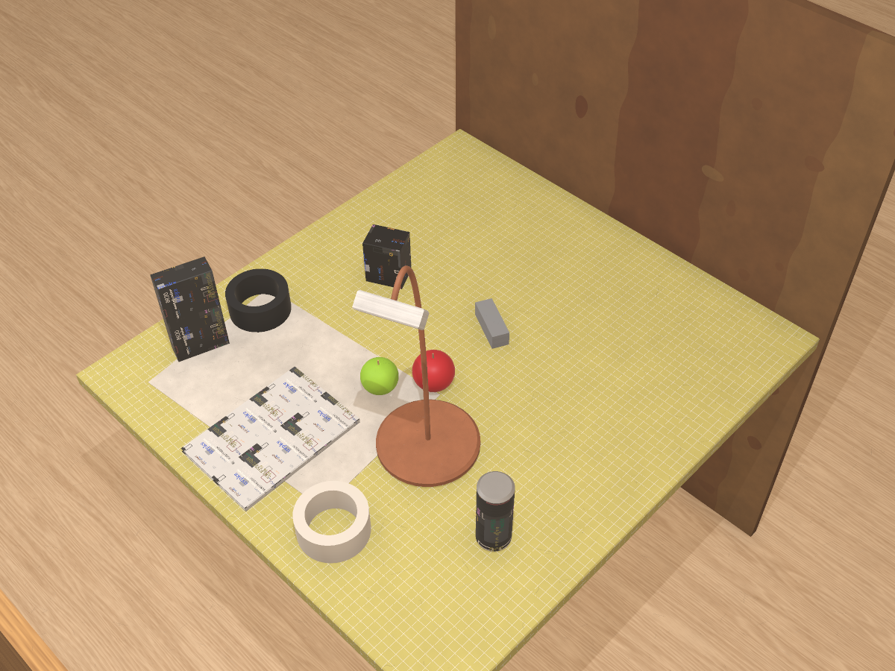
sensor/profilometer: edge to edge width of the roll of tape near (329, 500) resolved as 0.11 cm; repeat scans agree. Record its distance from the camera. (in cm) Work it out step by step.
0.11 cm can't be right, so I'll go by the picture.
Actual size ~ 10.7 cm
Opposite edges: (295, 529), (369, 514)
Size in pixels = sqrt((369 - 295)**2 + (529 - 514)**2) = 76 px
Focal length ~ 1070 px
Depth = focal length * actual size / size in pixels = 1070 * 10.7 / 76 = 150.6 cm
